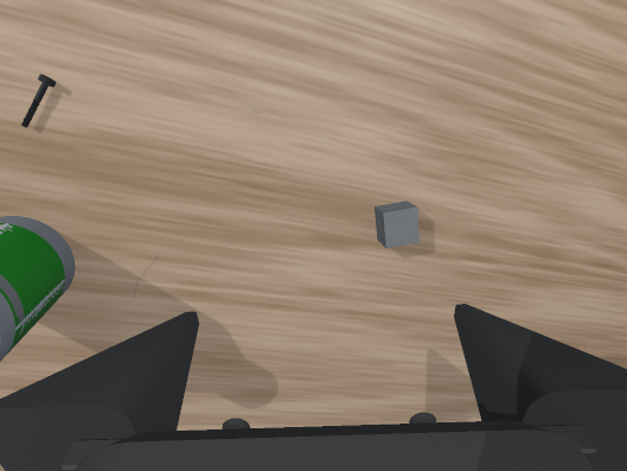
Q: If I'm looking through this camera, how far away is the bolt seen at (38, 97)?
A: 0.206m
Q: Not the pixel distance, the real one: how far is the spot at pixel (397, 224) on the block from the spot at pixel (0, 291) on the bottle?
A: 0.196m
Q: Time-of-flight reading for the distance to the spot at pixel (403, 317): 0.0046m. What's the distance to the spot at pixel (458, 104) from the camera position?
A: 0.249m
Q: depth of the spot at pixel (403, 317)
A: 0.0046m can't be right. It looks like about 0.287m.
